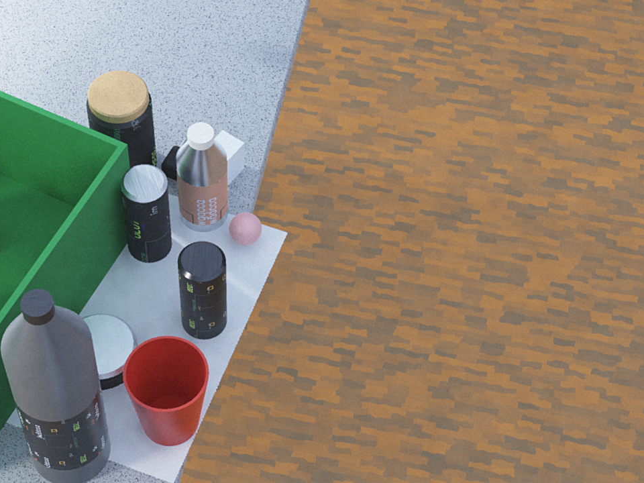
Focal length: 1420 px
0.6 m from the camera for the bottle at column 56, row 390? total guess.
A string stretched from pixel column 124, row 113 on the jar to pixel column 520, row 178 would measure 1.39 m.
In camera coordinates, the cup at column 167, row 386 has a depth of 1.59 m.
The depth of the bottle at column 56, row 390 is 1.36 m.
